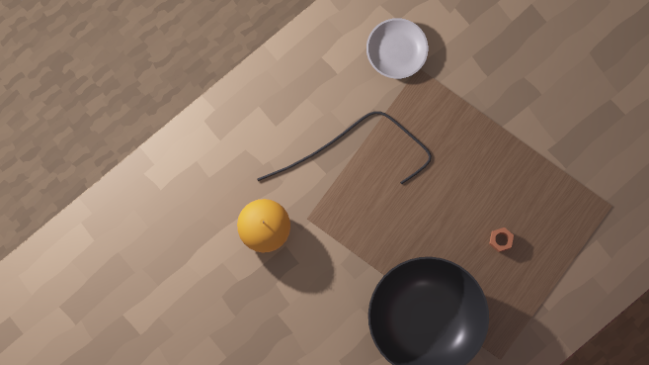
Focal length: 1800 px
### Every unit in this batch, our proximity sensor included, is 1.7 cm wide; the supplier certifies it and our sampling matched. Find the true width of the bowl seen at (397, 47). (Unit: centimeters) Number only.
9

